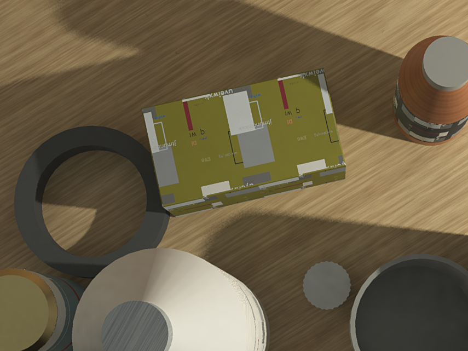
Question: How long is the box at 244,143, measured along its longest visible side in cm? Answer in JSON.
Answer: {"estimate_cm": 11.9}

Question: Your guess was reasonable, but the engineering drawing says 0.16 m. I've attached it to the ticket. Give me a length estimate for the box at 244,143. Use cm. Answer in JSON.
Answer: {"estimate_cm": 16}

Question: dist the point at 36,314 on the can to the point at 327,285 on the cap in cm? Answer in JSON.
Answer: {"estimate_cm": 27.6}

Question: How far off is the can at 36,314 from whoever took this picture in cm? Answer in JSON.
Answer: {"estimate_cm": 101}

